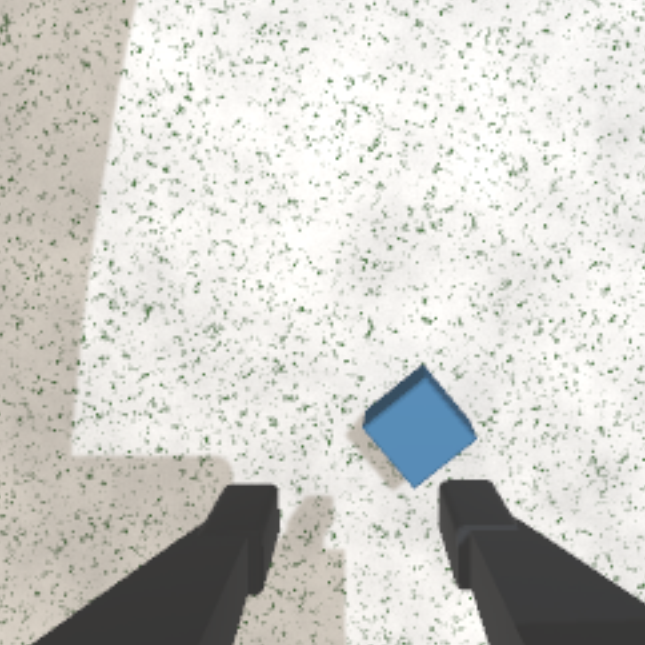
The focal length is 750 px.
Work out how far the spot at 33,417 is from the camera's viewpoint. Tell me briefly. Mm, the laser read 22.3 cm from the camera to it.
From what you told me, 22.3 cm.

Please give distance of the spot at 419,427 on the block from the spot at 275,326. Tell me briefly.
I get 5.1 cm.

